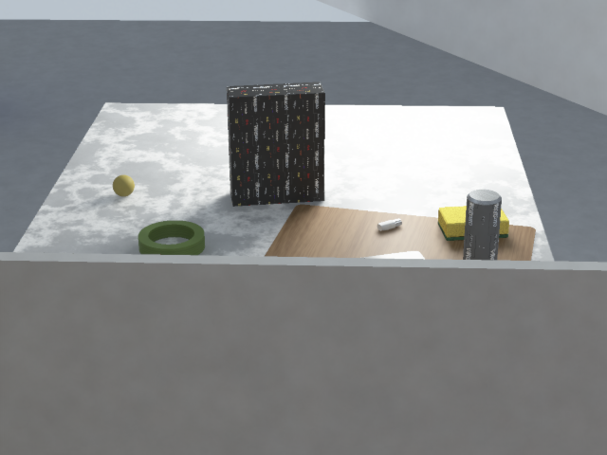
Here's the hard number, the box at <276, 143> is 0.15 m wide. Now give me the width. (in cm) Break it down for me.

Real size = 15.0 cm (given)
Answer: 15.0 cm
